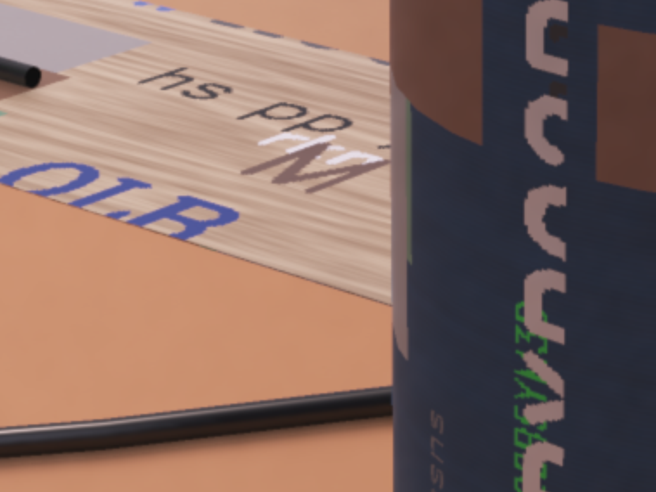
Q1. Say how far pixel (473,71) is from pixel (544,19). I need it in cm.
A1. 1 cm

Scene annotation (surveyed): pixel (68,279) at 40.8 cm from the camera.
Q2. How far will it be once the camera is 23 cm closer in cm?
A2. 17.8 cm

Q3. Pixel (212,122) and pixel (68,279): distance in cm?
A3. 6.7 cm

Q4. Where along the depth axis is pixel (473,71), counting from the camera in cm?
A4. 25.8 cm

